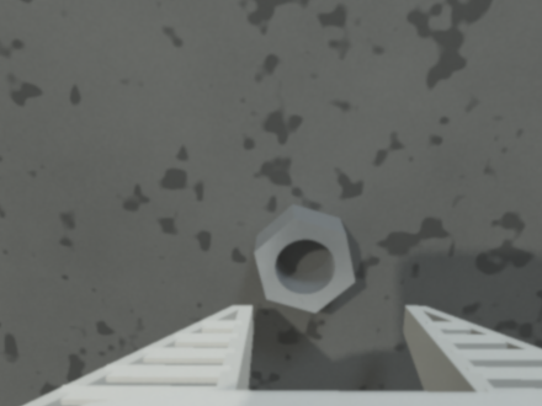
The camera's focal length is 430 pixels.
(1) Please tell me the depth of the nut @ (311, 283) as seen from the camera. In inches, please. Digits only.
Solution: 3.7
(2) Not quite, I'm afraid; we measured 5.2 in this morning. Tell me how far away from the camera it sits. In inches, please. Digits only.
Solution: 5.2
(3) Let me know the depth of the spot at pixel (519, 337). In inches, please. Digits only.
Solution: 5.7
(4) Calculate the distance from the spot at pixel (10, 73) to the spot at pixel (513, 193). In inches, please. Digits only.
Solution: 6
